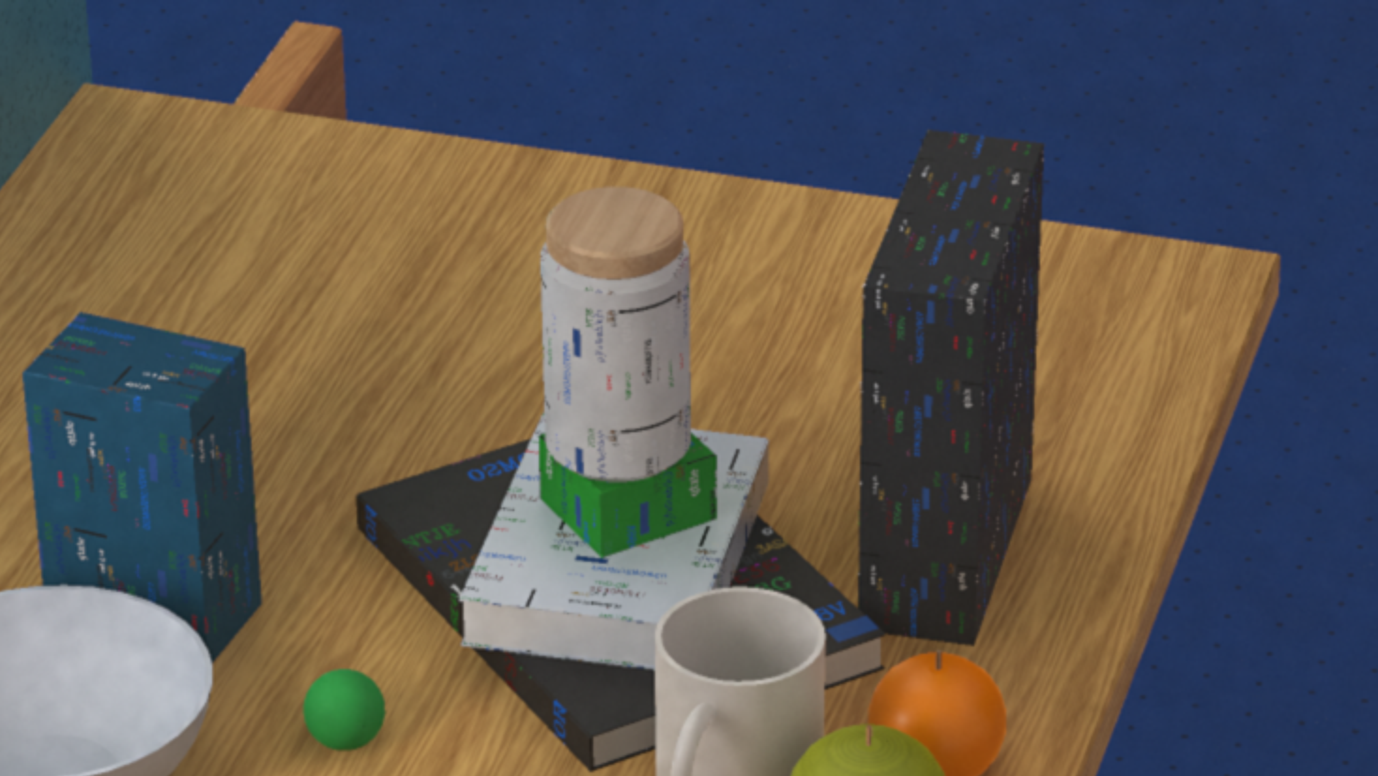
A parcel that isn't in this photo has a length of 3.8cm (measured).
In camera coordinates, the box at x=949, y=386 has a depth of 253cm.
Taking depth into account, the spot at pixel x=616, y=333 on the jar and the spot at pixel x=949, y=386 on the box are 16cm apart.
